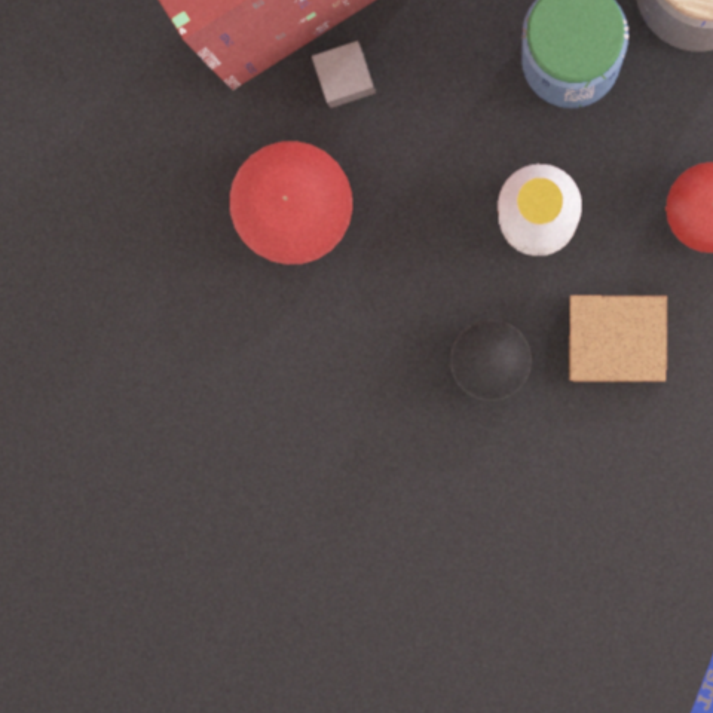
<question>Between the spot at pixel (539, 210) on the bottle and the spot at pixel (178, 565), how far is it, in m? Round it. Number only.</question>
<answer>0.4</answer>
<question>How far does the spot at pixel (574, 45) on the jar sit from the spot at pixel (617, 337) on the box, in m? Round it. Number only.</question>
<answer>0.2</answer>
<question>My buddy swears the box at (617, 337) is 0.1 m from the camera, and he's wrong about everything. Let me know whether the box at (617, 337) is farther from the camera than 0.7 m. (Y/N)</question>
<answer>Y</answer>
